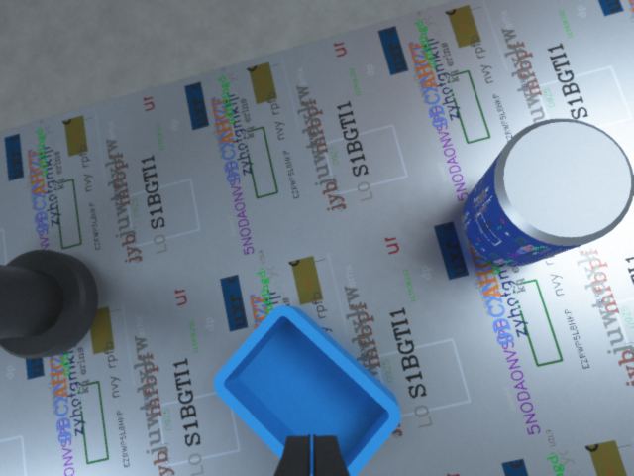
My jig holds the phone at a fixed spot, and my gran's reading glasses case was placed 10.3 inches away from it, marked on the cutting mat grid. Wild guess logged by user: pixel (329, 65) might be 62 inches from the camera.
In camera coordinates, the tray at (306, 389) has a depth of 14 inches.
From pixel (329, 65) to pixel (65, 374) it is 13.6 inches.
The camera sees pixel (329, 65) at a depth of 15.9 inches.
